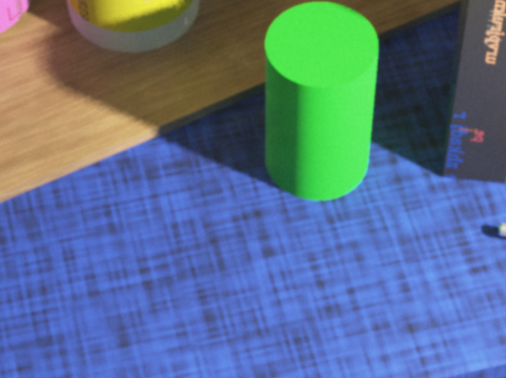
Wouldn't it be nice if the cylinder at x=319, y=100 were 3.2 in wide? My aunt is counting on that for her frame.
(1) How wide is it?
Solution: 1.9 in
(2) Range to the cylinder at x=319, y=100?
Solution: 27.9 in
